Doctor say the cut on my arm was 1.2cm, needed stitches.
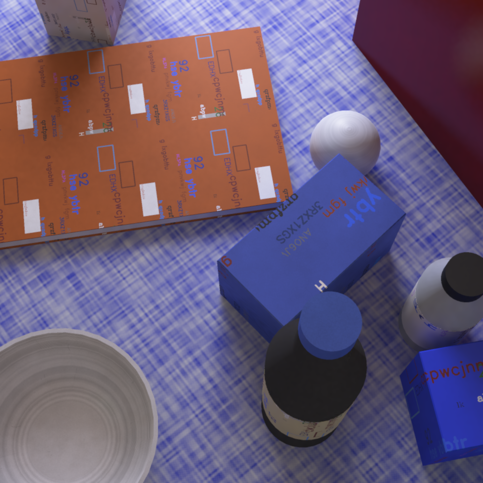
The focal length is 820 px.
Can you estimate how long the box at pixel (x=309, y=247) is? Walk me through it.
Depth ≈ 60.6 cm
Edge pixels: (239, 313), (379, 190)
Size in the image = √((379 − 239)² + (313 − 190)²) = 186 px
Physical size = depth × size in the image ÷ focal length = 60.6 × 186 ÷ 820 = 13.7 cm
